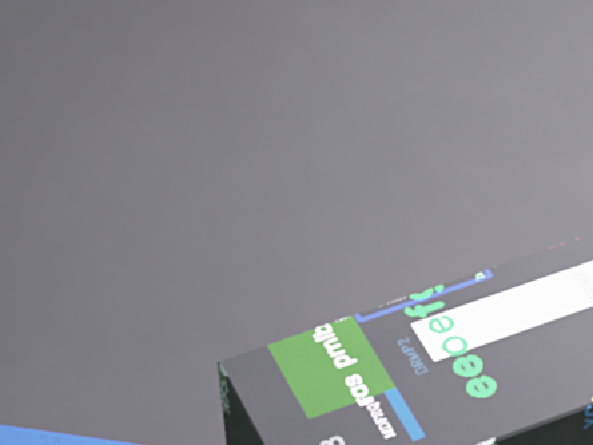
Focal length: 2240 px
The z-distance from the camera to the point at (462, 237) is 100.3 cm.
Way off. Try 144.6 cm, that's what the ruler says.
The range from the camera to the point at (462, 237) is 144.6 cm.
